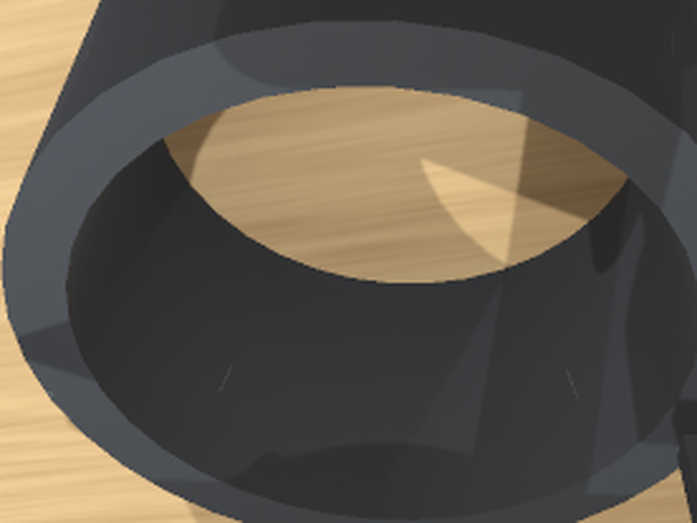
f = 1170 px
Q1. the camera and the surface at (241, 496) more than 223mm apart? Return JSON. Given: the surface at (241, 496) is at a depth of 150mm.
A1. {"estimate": false}

